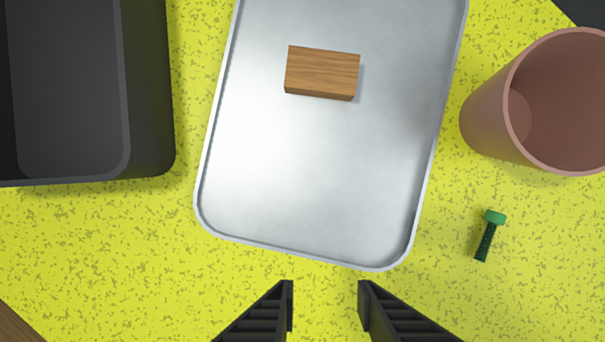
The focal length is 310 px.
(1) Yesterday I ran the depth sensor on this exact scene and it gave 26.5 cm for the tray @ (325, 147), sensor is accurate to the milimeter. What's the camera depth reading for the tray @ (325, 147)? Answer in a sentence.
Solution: That's given as 26.5 cm.
